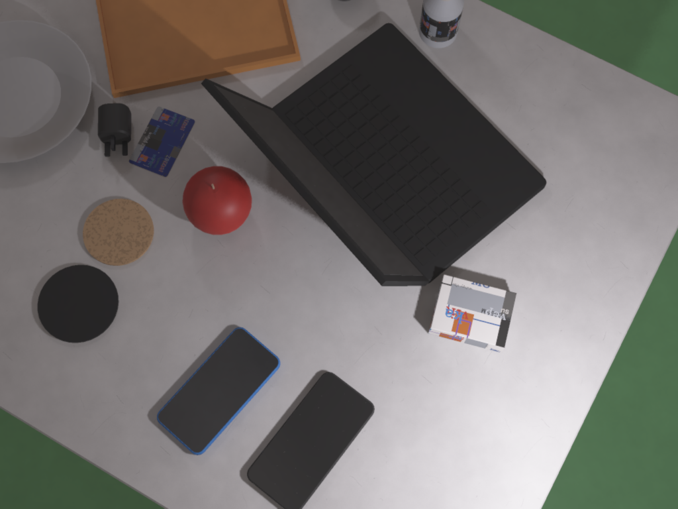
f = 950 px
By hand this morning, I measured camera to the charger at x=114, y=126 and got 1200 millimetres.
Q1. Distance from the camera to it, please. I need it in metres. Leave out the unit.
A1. 1.2

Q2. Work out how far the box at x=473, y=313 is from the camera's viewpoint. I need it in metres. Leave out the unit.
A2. 1.137

